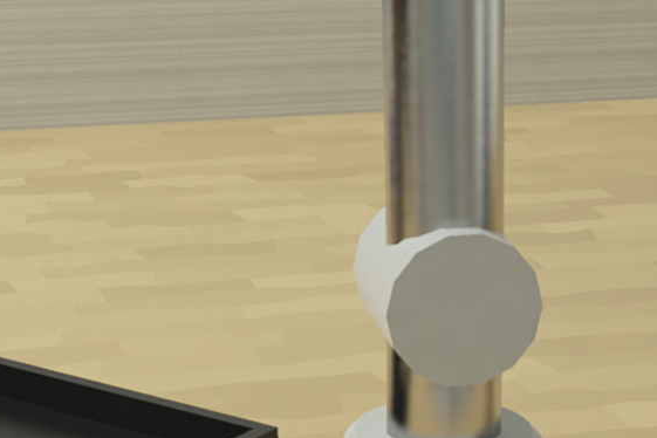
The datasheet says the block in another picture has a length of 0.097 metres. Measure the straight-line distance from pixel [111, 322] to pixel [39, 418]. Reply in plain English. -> In the real scene, pixel [111, 322] and pixel [39, 418] are separated by 0.148 metres, point to point.
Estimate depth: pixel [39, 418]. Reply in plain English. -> The scene depth at pixel [39, 418] is 0.856 metres.
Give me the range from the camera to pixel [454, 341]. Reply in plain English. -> In camera coordinates, pixel [454, 341] has a depth of 0.708 metres.
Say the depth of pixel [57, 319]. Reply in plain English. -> Seen from the camera, pixel [57, 319] lies at a depth of 1.006 metres.
